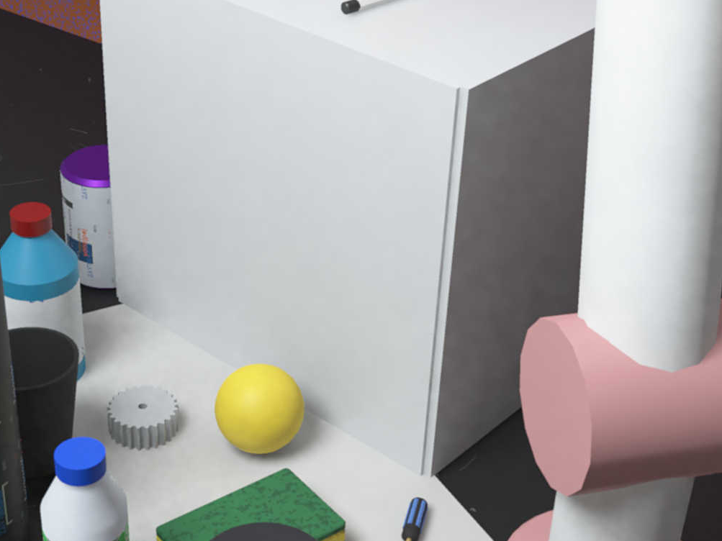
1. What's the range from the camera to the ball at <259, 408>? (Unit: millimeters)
975
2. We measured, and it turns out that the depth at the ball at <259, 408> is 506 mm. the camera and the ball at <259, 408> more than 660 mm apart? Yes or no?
no
